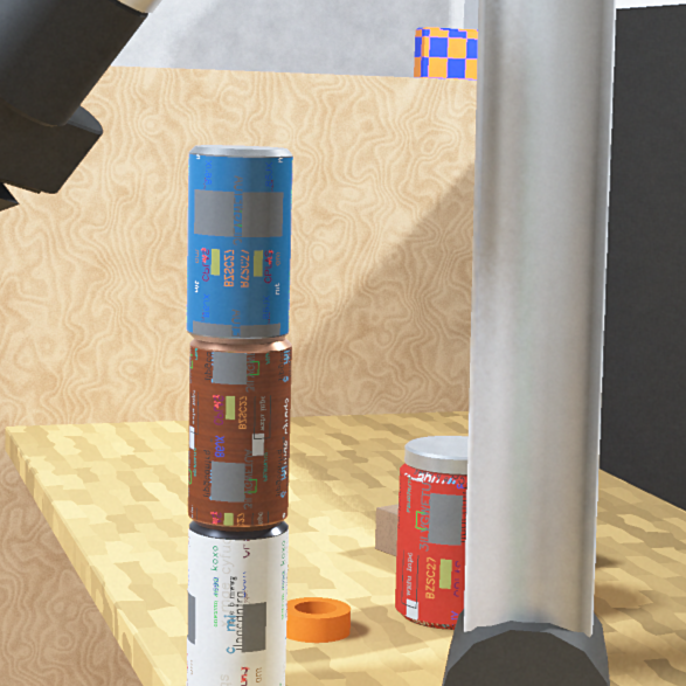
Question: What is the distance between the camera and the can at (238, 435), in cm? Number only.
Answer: 106.8

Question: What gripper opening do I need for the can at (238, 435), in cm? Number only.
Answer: 6.5

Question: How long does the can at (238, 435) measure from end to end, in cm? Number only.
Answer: 12

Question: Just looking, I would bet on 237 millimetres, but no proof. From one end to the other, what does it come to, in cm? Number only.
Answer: 12

